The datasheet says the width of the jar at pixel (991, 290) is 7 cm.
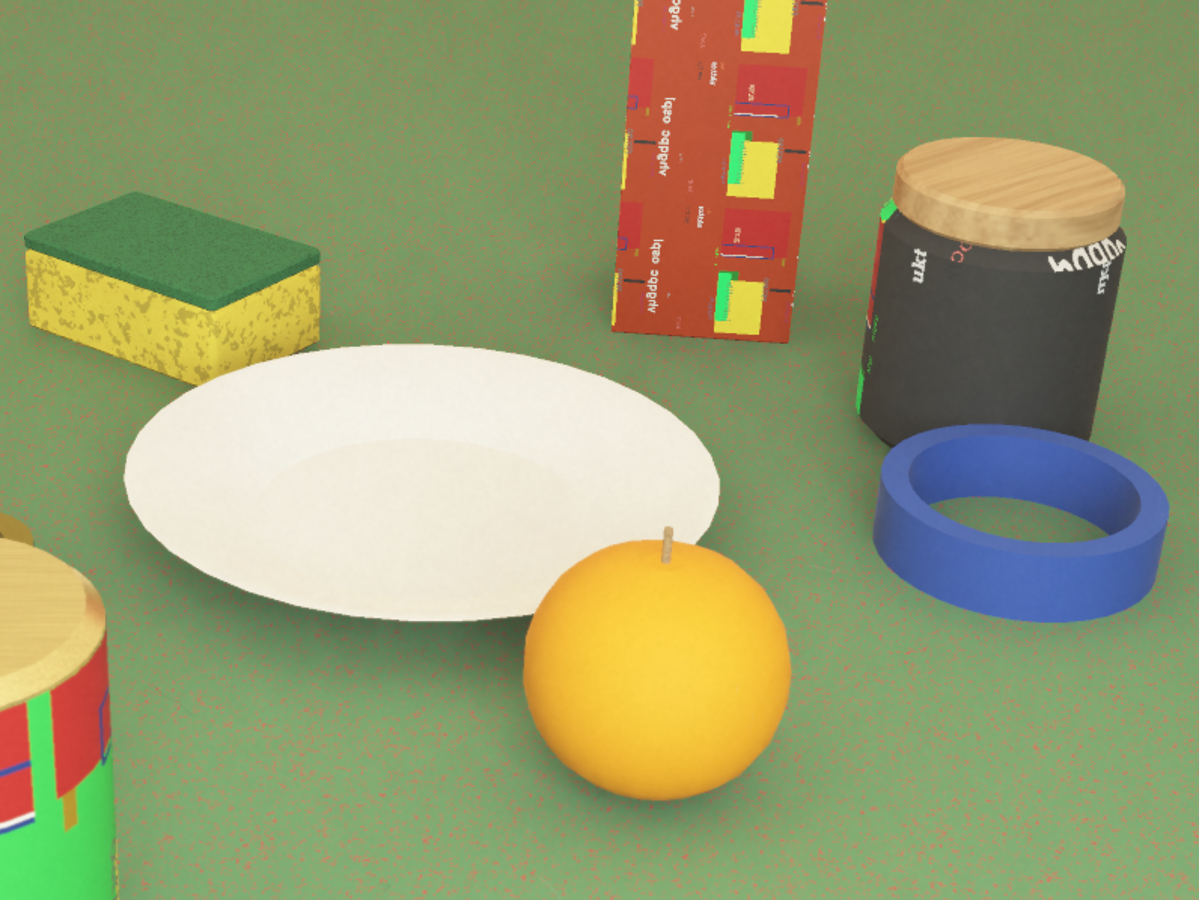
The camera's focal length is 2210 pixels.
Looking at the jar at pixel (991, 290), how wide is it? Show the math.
Real size = 7.0 cm (your figure)
Answer: 7.0 cm
